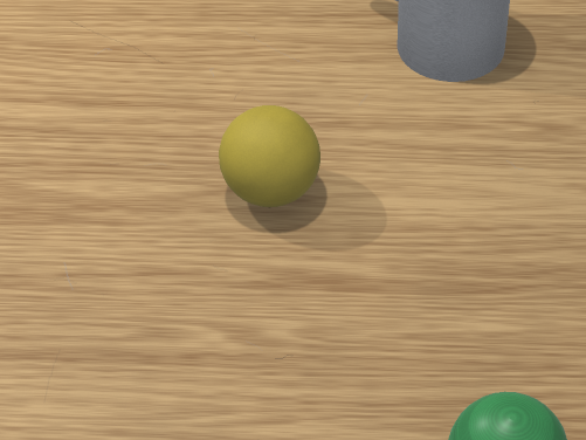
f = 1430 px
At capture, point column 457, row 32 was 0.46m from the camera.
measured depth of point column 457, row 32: 0.46m.
